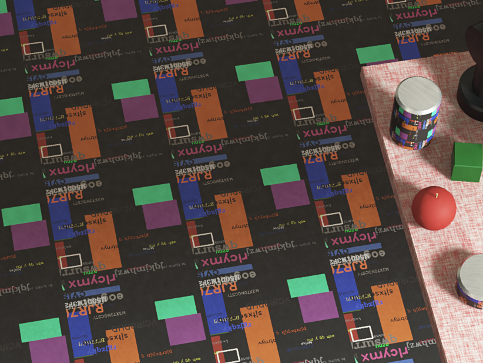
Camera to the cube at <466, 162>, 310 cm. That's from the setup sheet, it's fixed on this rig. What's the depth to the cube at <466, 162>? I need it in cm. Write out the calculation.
Depth ≈ 310.0 cm (given)
Answer: 310.0 cm
